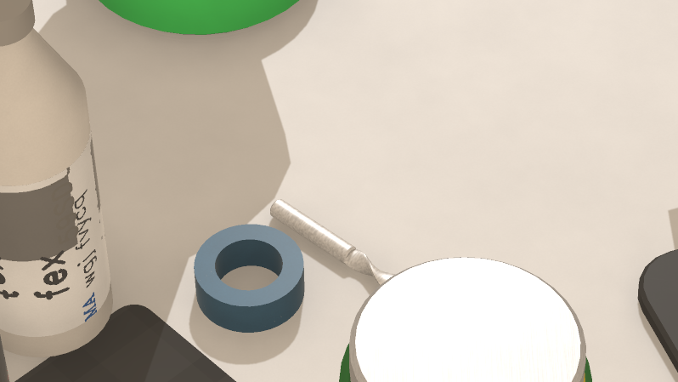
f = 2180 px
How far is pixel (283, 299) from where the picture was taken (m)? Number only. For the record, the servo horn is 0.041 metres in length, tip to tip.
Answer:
1.015
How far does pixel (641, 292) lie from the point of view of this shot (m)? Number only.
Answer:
1.027
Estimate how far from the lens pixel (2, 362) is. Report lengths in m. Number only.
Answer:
0.809
